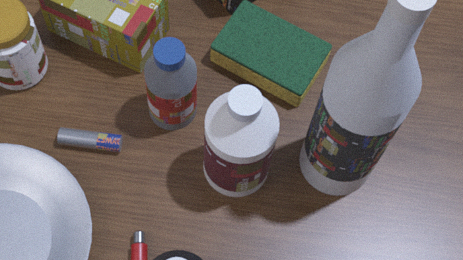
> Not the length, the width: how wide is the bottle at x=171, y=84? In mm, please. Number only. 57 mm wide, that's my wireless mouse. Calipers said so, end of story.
49
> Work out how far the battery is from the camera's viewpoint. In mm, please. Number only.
721
